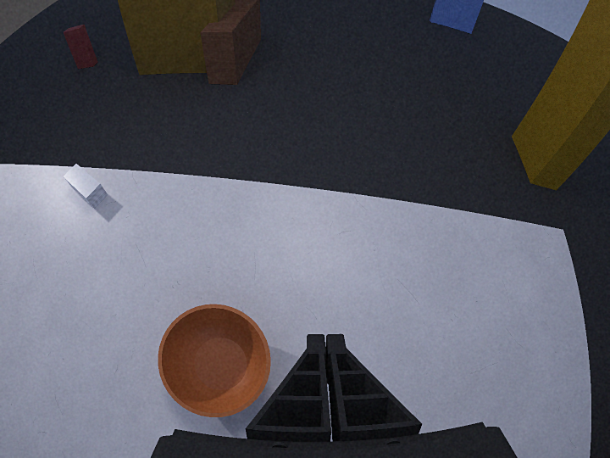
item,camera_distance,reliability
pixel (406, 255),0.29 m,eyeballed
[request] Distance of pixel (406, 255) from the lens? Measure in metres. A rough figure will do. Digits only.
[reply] 0.28
